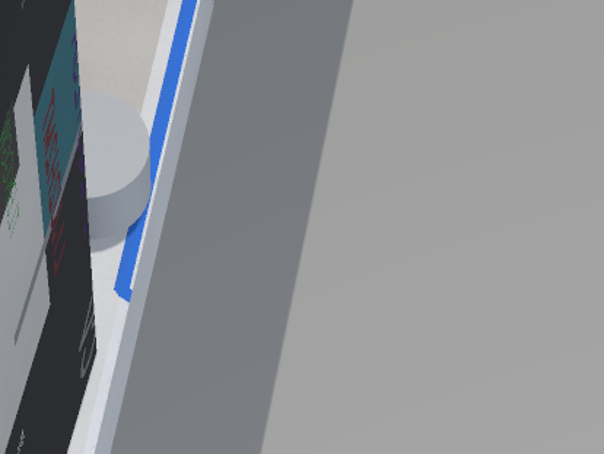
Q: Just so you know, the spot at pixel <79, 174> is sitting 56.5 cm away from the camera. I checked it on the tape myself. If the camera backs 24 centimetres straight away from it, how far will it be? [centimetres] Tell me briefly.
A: Going by the figure you gave, it's 80.5 centimetres.
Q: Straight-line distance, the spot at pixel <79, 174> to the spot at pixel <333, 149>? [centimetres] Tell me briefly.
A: It comes to 99 centimetres.
